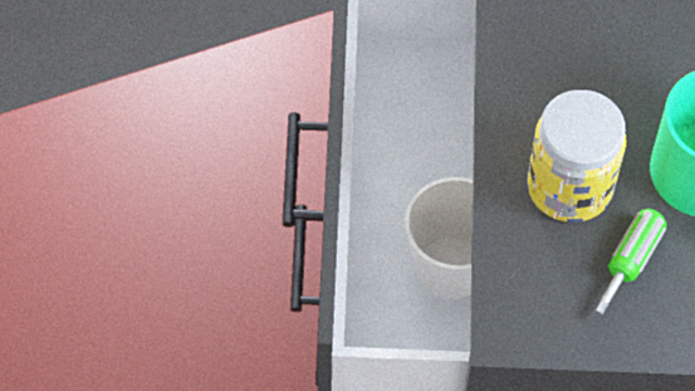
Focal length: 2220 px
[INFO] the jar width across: 0.2 ft.
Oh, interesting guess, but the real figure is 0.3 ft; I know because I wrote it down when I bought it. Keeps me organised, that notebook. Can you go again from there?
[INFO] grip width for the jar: 0.3 ft.
